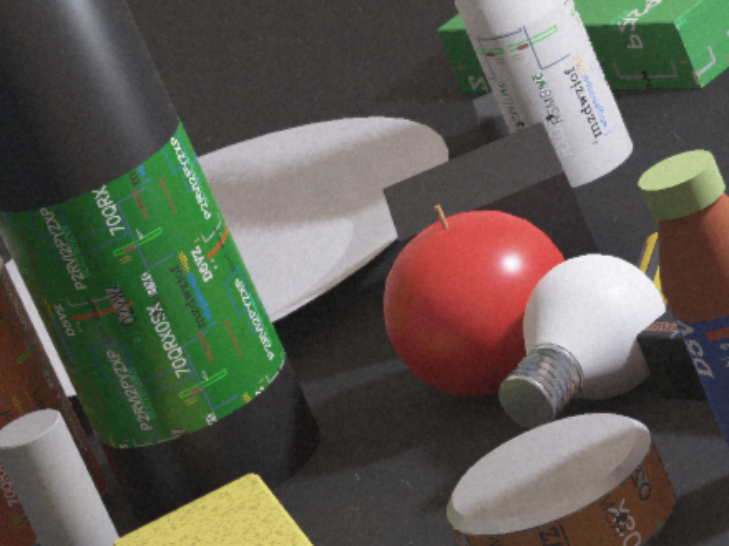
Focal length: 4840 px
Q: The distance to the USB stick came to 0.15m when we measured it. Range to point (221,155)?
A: about 2.4m
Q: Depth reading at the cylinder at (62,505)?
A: about 2m
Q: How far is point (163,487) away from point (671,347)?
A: about 0.24m
